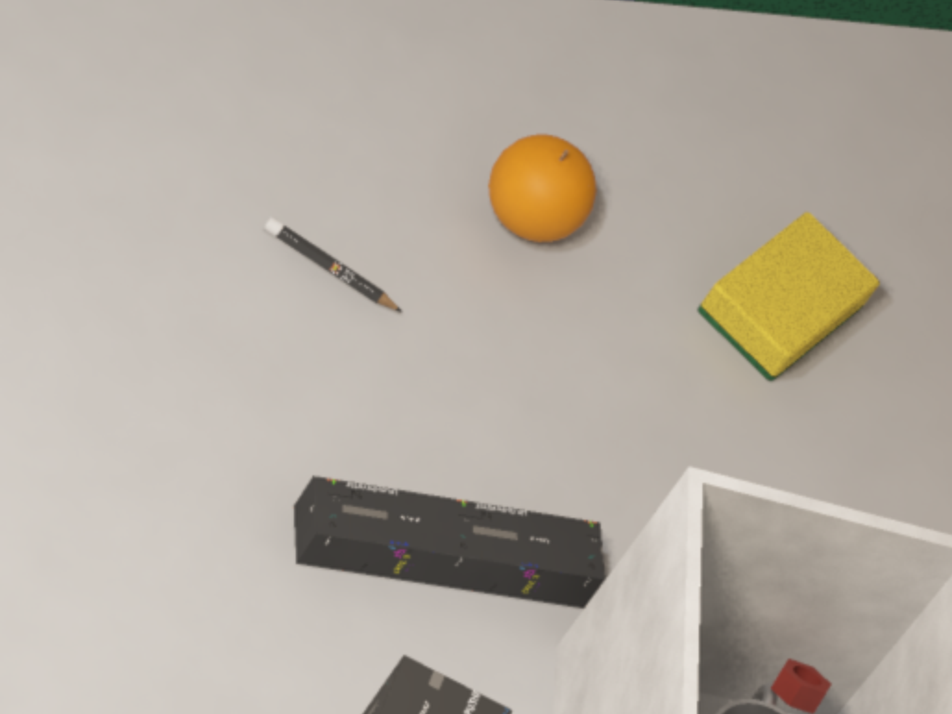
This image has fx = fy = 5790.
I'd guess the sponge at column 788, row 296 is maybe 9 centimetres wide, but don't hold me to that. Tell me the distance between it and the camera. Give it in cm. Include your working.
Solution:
Physical span ≈ 7.5 cm
Opposite edges: (748, 256), (827, 334)
Span in pixels = √((827 - 748)² + (334 - 256)²) = 111 px
Depth = focal length × physical span / span in pixels = 5790 × 7.5 / 111 = 391.2 cm
